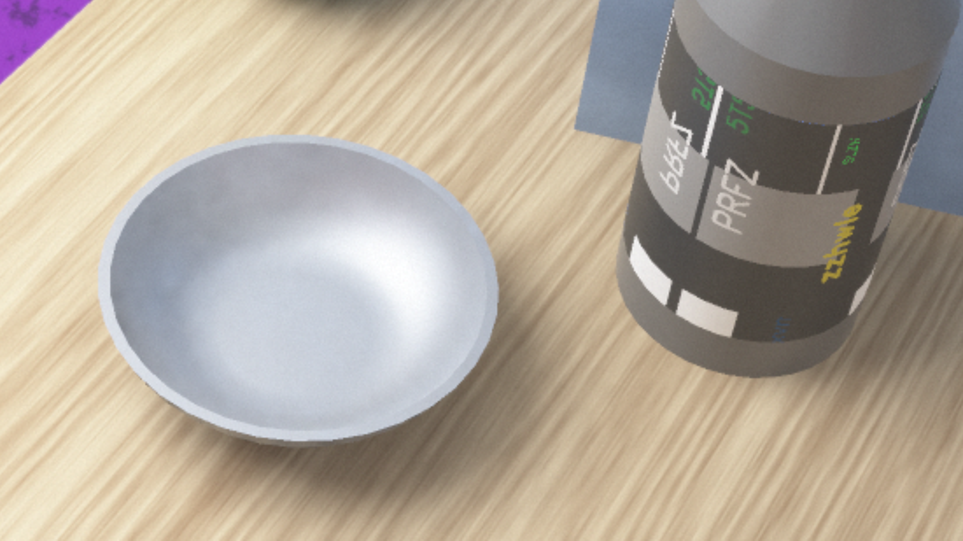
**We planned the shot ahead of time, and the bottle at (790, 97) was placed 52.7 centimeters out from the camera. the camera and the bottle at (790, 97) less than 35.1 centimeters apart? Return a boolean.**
False

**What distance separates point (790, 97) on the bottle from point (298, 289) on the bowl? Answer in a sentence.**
I get 14.1 centimeters.

